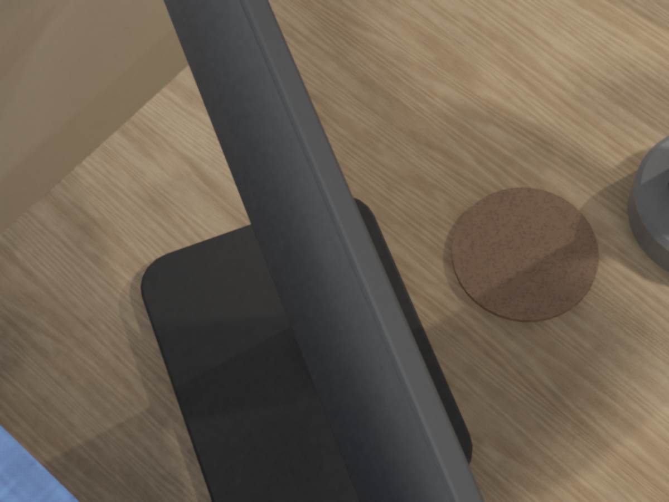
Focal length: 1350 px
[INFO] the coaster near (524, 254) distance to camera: 0.93 meters
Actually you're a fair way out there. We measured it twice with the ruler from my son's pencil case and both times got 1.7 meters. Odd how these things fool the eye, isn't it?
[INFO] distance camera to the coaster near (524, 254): 1.7 meters
